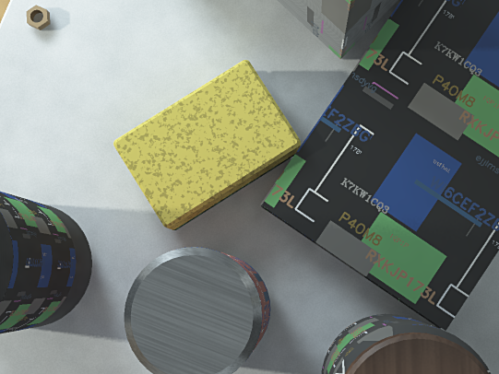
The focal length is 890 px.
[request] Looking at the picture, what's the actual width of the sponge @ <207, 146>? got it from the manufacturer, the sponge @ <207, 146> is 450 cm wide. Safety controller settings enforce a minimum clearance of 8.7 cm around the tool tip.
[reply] I think there's been a mix-up: it looks like 6.4 cm, not 450 cm.
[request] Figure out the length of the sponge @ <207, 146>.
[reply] 9.3 cm
